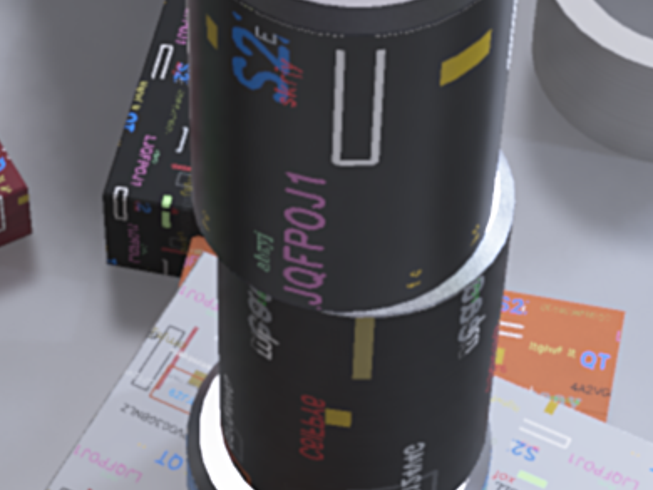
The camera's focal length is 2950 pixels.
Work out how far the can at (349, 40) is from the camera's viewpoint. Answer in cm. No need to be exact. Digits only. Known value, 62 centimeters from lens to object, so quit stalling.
62
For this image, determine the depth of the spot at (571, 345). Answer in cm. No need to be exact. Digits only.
91
